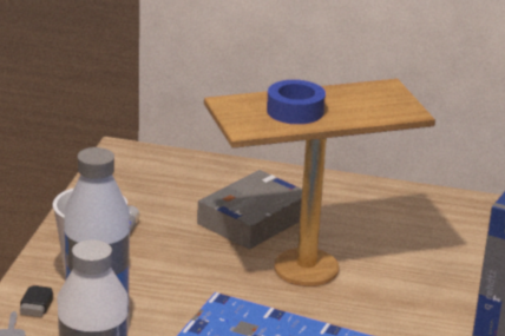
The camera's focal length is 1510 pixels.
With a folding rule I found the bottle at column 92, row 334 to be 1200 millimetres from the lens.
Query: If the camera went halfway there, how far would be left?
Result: 600 millimetres
